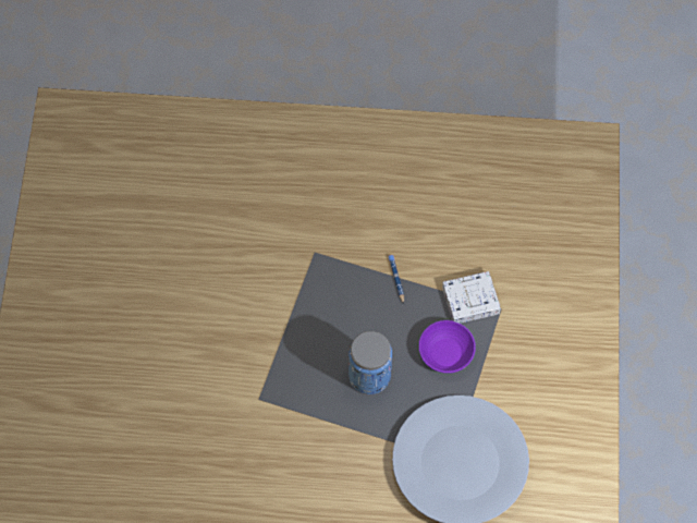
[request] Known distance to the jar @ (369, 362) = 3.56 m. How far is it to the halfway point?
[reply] 1.78 m
